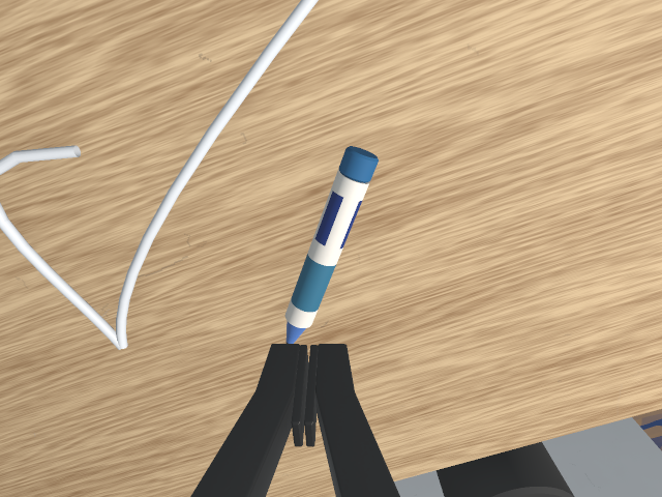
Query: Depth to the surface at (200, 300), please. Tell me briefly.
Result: It's about 202 millimetres away.
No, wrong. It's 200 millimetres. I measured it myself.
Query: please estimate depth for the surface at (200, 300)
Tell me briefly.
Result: It's 200 millimetres away.
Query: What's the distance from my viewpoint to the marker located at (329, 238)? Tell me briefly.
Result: The camera is 173 millimetres from the marker located at (329, 238).
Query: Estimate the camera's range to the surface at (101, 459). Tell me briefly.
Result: The camera is 250 millimetres from the surface at (101, 459).
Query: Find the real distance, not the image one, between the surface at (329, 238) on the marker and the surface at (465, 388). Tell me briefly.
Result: 141 millimetres
